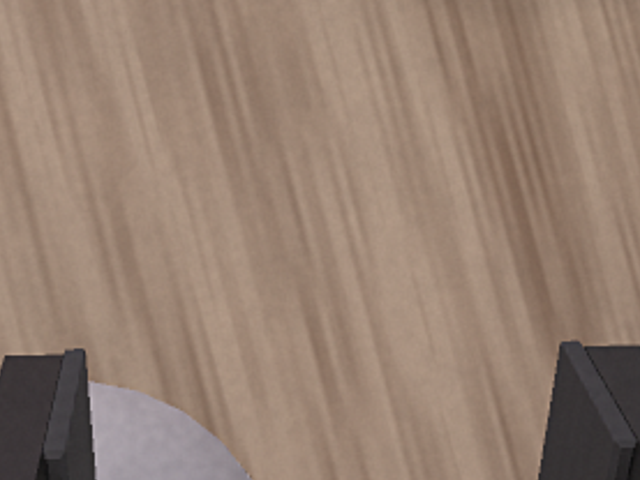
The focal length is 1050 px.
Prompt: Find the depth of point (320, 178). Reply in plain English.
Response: That's 188 millimeters.

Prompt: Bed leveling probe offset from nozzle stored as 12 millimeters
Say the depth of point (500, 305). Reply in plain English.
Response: 199 millimeters from the camera.

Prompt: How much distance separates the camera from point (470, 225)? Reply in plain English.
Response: I'd estimate 199 millimeters.

